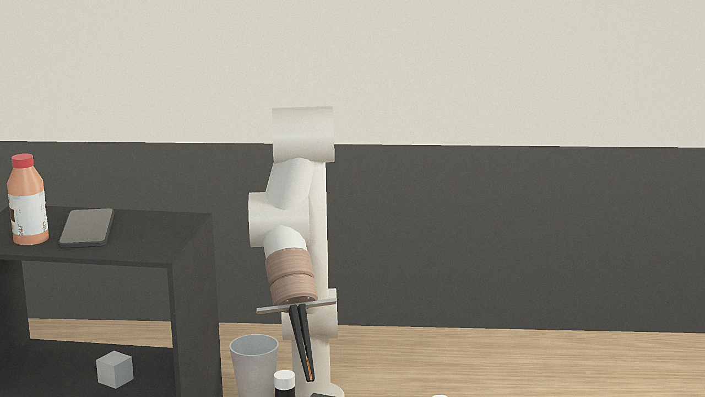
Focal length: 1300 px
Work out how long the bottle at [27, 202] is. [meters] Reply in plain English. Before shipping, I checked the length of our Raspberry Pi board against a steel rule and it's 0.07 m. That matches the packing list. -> Approximately 0.13 m.
